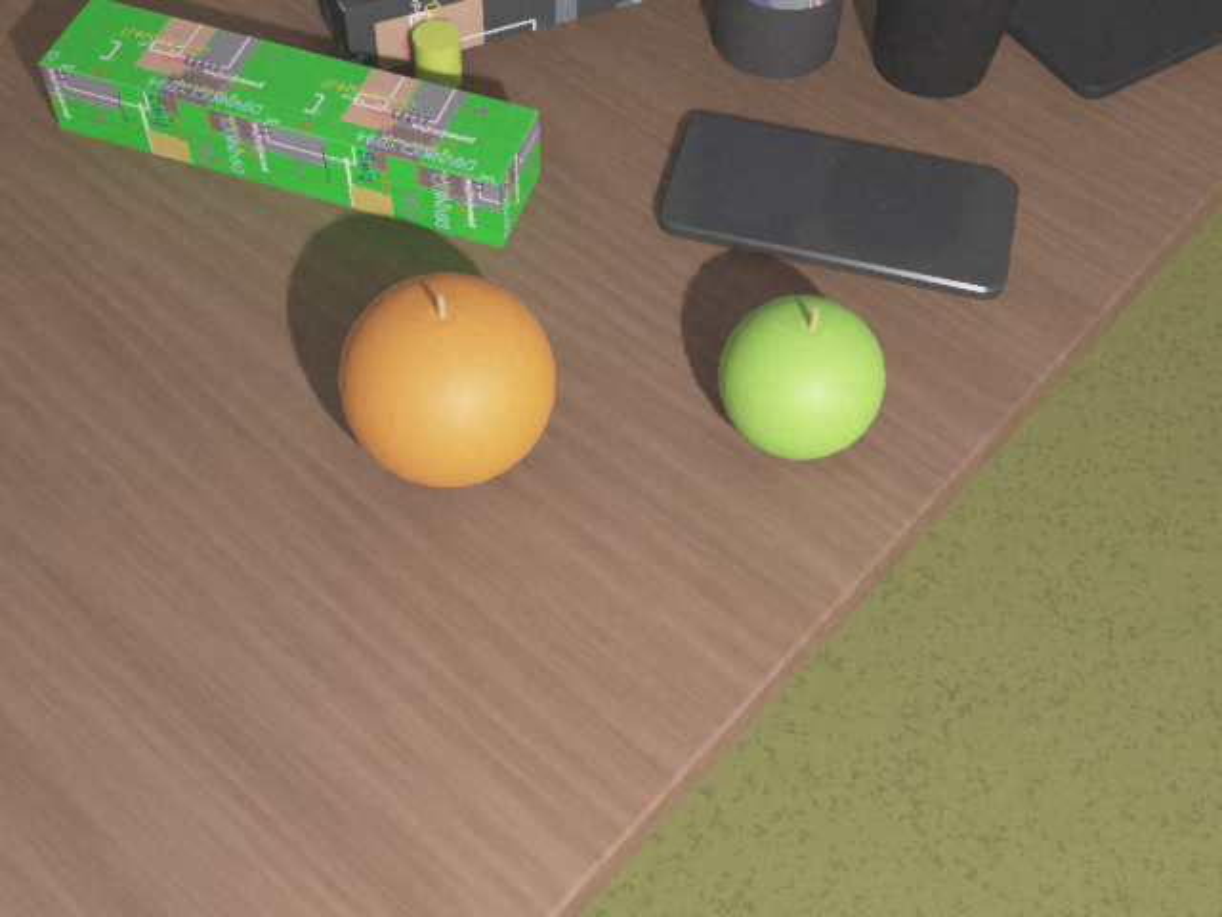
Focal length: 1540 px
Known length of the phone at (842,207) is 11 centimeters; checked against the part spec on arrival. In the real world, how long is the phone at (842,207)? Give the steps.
True size = 11.0 cm (your figure)
So the length is 11.0 cm.
